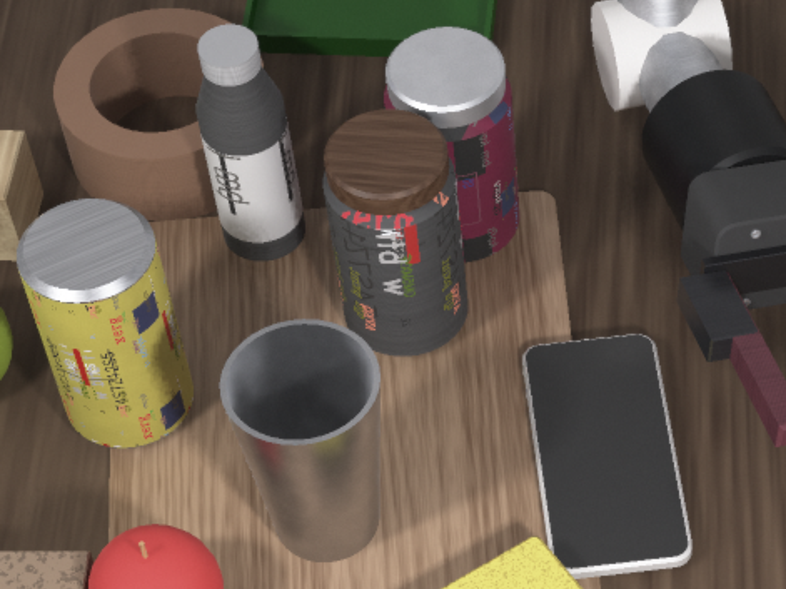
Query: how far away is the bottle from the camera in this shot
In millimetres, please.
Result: 1209
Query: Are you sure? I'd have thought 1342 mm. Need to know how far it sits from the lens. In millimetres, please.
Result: 1209
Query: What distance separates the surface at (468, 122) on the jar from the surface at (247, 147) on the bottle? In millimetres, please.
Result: 116
